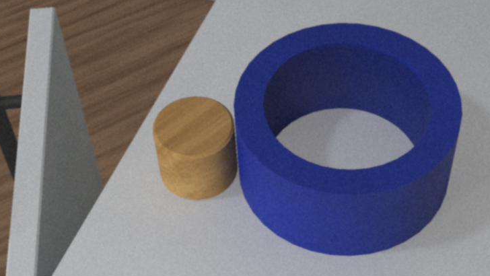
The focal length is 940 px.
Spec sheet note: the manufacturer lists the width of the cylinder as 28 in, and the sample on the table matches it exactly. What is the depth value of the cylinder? about 16.9 in
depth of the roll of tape about 18.5 in
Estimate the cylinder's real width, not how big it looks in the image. 28 in can't be right. It looks like about 1.4 in.
